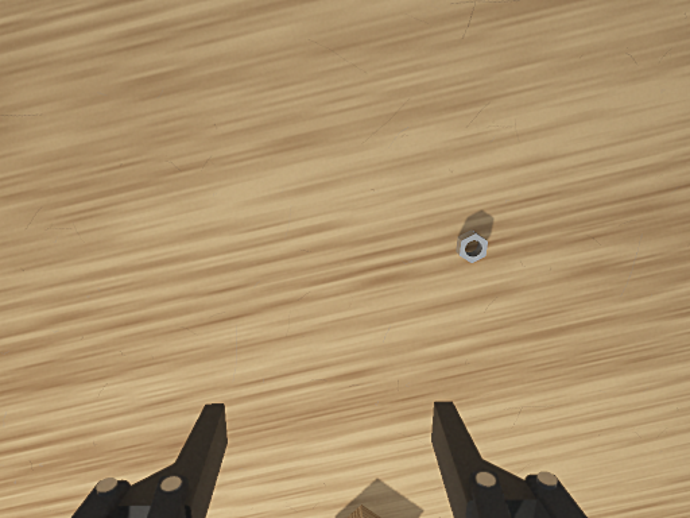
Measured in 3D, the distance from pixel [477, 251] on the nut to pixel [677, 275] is 13.4 centimetres.
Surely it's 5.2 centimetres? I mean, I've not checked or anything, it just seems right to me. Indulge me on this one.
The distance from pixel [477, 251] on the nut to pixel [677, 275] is 13.4 centimetres.
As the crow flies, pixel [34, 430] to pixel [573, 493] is 38.9 centimetres.
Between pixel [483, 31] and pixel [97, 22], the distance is 19.8 centimetres.
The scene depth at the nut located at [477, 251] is 29.5 centimetres.
